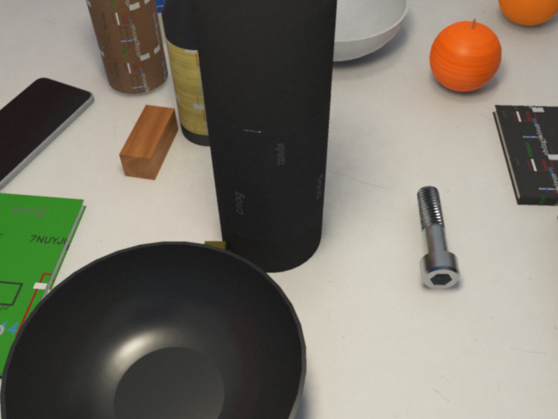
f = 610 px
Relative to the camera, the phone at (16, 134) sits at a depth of 0.617 meters.
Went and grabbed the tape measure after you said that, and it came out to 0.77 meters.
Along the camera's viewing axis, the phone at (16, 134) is 0.77 meters out.
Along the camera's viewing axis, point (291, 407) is 0.476 meters out.
